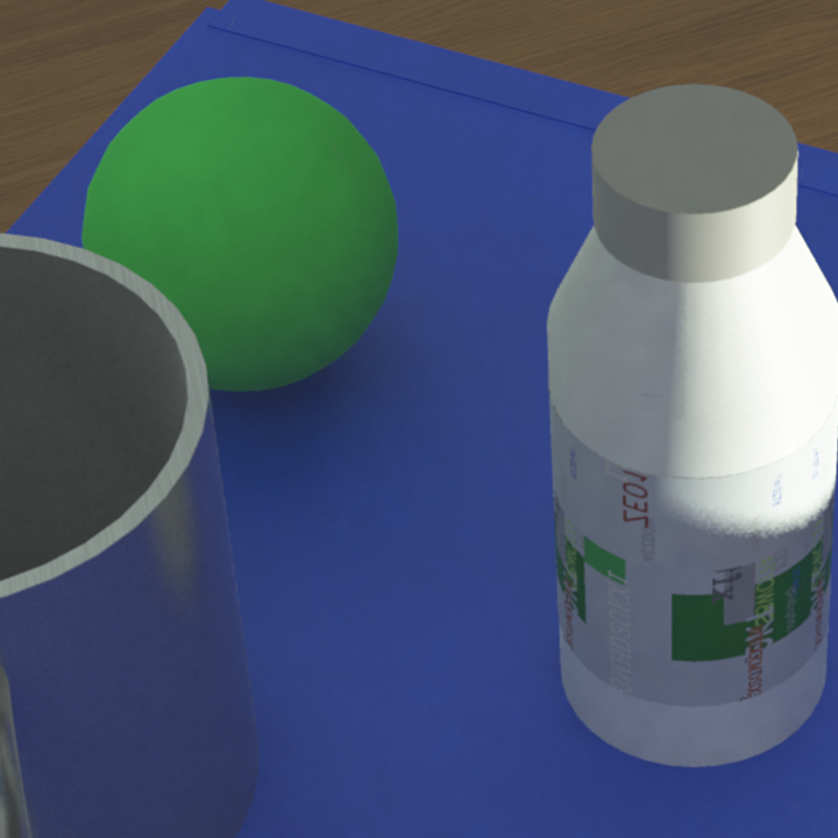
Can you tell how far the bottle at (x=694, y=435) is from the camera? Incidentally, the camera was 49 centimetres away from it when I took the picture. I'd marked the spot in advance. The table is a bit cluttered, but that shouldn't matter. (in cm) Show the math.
Distance from the camera ≈ 49.0 cm, as given
There's nothing to calculate: the depth is 49.0 cm.
